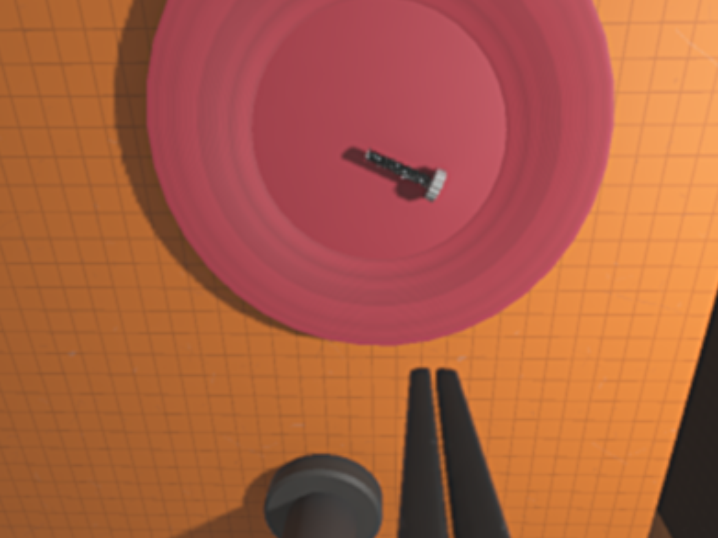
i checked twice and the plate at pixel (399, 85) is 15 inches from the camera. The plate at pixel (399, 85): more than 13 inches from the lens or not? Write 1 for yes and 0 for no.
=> 1
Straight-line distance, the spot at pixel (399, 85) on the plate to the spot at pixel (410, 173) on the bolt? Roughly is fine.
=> Straight line: 2 inches.
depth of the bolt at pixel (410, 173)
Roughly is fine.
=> That's 15 inches.
